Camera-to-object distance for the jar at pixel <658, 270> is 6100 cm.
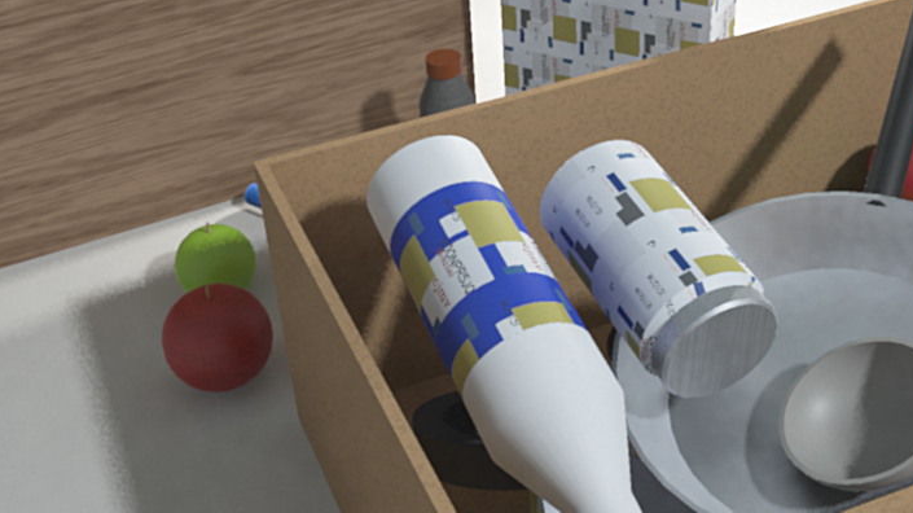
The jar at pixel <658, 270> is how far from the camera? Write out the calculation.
6100 cm can't be right, so I'll go by the picture.
True size ≈ 15.7 cm
Endpoints: (565, 165), (745, 375)
Size in pixels = √((745 − 565)² + (375 − 165)²) = 277 px
Focal length ≈ 1330 px
Depth = focal length × true size ÷ size in pixels = 1330 × 15.7 ÷ 277 = 75.4 cm
